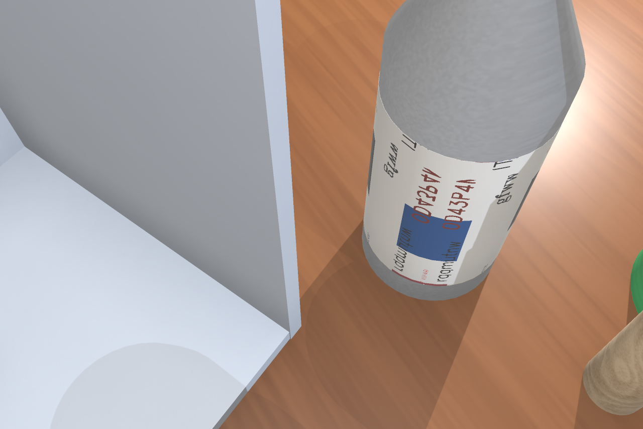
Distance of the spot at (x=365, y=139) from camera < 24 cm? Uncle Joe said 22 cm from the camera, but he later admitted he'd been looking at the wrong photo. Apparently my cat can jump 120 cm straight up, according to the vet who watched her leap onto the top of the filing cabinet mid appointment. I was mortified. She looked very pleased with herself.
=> No.
